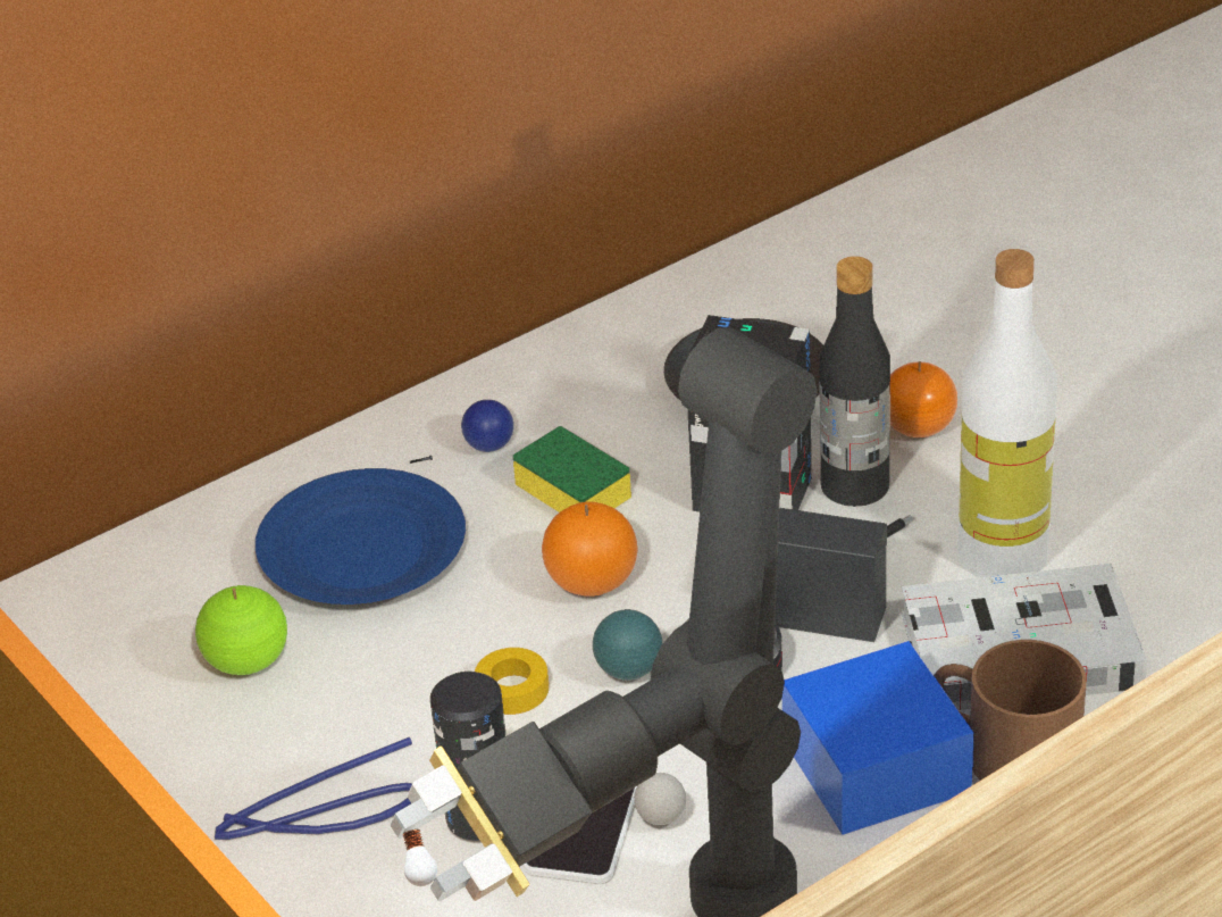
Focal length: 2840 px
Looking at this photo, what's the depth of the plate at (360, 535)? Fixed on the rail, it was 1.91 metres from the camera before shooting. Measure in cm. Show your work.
Distance from the camera ≈ 191.0 cm (from the question)
There's nothing to calculate: the depth is 191.0 cm.
